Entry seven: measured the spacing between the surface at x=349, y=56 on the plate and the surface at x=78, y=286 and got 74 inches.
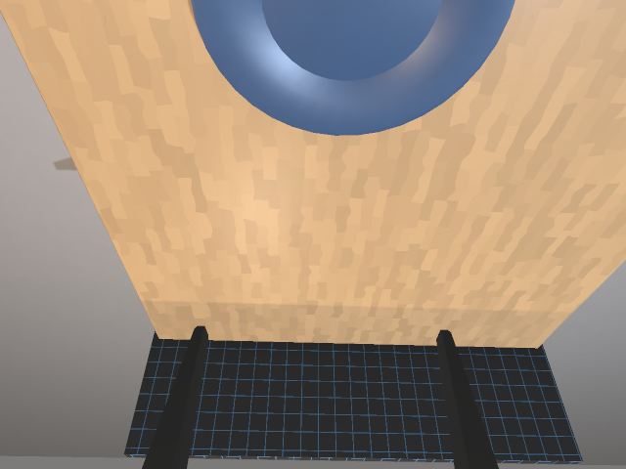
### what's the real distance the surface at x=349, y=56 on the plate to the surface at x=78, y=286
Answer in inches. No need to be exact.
74 inches

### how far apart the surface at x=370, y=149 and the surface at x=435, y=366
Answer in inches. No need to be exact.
20 inches

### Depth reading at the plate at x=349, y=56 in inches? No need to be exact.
15 inches

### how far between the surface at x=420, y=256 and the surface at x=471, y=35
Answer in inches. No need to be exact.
13 inches

